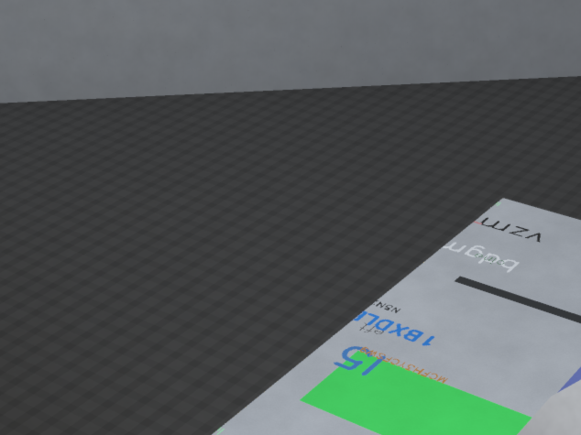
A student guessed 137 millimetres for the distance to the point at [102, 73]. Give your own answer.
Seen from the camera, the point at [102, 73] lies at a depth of 3113 millimetres.
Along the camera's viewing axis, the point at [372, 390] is 751 millimetres out.
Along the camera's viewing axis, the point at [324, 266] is 2408 millimetres out.
